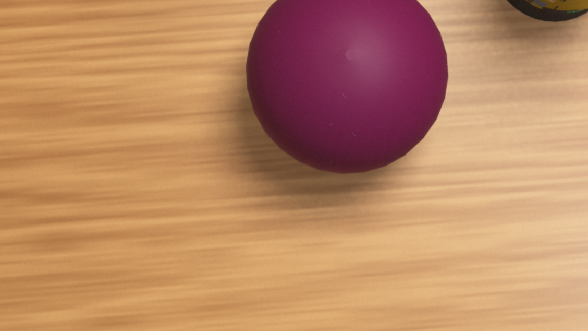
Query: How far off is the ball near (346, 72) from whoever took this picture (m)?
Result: about 0.352 m
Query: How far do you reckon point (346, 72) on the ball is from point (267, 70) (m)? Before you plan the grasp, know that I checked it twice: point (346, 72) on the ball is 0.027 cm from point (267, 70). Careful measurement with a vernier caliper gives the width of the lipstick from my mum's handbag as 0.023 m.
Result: Roughly 0.027 m. The 0.027 cm figure must have the wrong number or unit.
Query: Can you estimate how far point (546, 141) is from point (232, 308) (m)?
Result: about 0.127 m
